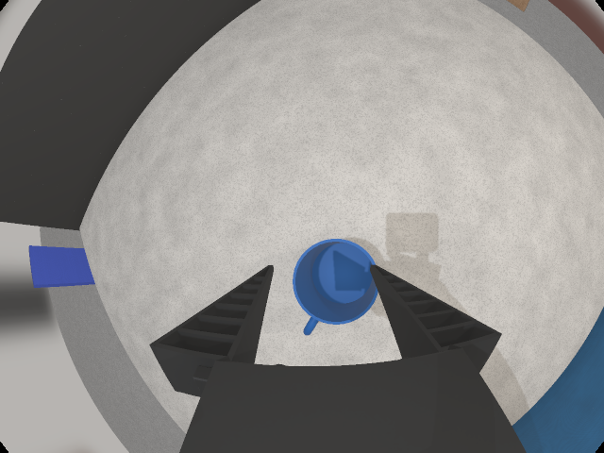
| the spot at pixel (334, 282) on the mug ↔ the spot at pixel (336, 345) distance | 9.6 centimetres |
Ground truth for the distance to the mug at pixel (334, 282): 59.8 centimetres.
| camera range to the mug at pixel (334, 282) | 59.8 centimetres |
